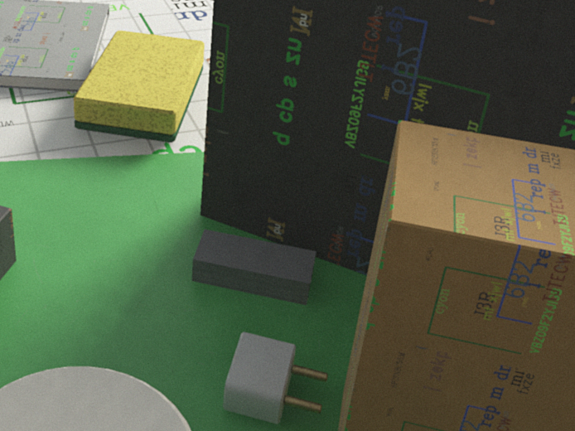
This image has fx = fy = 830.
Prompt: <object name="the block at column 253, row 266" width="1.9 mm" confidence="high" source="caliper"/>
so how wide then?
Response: It looks closer to 30 mm, so I'd double-check that 1.9 mm.

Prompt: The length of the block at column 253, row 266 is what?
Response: close to 64 mm

